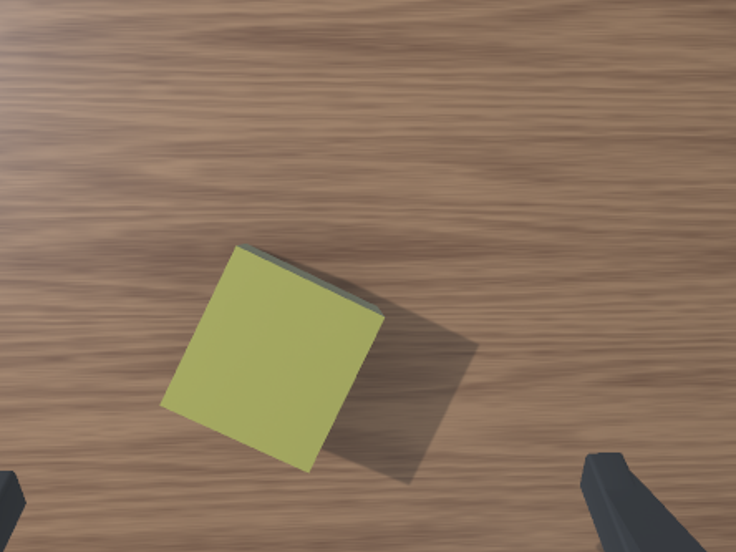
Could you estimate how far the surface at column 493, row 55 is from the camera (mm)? 272 mm
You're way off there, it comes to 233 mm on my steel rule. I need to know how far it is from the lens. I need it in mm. 233 mm
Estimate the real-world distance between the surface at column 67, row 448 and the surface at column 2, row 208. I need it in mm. 80 mm
